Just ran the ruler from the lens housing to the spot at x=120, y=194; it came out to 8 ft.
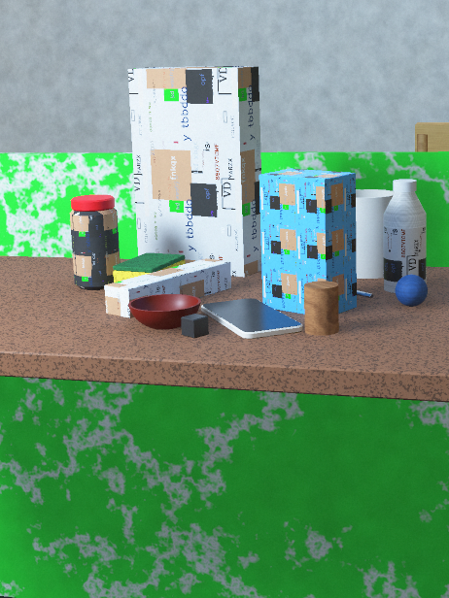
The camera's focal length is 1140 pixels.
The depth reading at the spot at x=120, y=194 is 8 ft.
